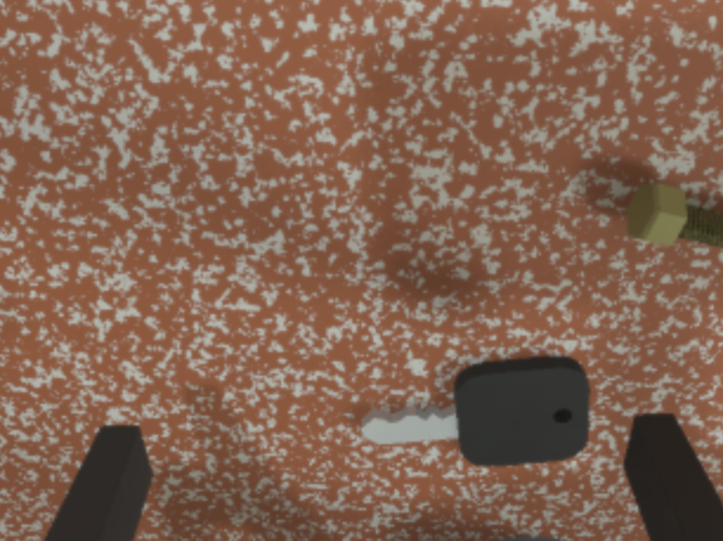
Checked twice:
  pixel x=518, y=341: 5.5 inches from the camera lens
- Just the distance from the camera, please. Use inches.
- 5.5 inches
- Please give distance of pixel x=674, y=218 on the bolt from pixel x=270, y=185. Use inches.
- 2.6 inches
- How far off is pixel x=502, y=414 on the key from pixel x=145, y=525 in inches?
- 3.5 inches
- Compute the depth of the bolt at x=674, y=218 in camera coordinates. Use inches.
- 4.4 inches
